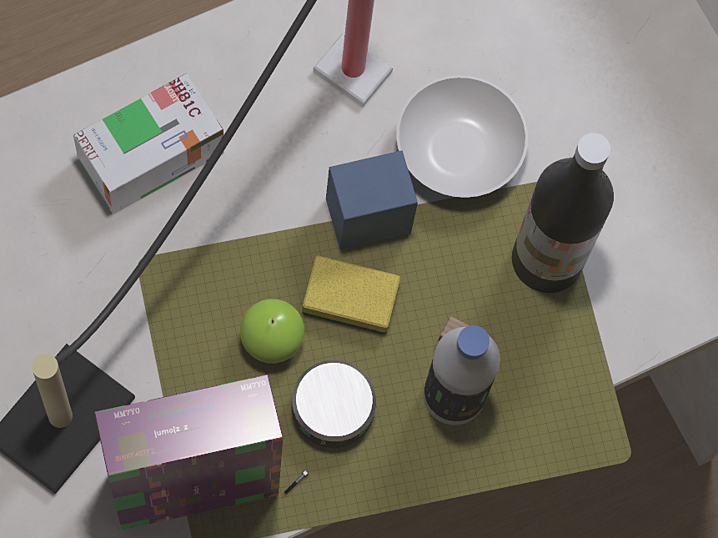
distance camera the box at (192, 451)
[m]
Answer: Around 1.86 m.
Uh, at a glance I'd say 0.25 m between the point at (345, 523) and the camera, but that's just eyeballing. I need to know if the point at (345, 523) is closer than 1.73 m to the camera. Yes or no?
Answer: no
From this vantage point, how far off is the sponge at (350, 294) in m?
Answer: Roughly 2.13 m from the viewpoint.
